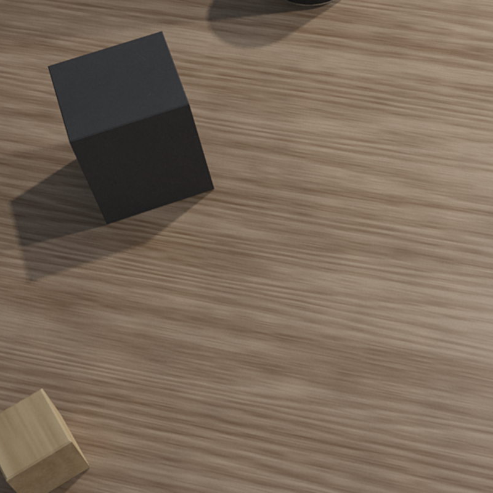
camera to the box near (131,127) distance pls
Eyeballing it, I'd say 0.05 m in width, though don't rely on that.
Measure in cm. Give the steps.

True size ≈ 8.0 cm
Endpoints: (72, 146), (190, 110)
Size in pixels = √((190 - 72)² + (146 - 110)²) = 123 px
Focal length ≈ 1110 px
Depth = focal length × true size / size in pixels = 1110 × 8.0 / 123 = 72.2 cm
